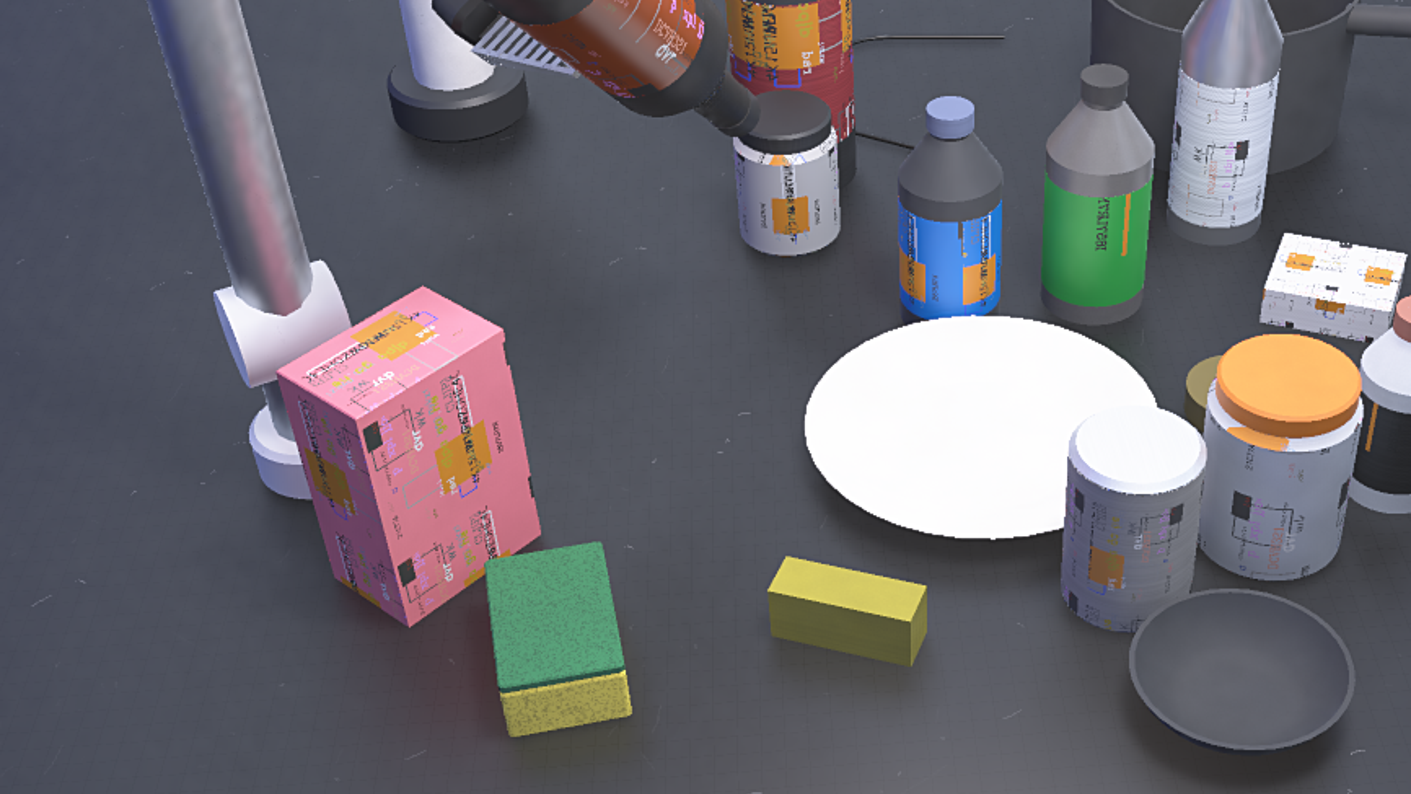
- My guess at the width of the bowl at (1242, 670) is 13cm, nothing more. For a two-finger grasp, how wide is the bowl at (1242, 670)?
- 11.7cm
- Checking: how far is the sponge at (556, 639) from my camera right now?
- 103cm
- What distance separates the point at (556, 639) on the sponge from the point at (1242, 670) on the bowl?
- 37cm
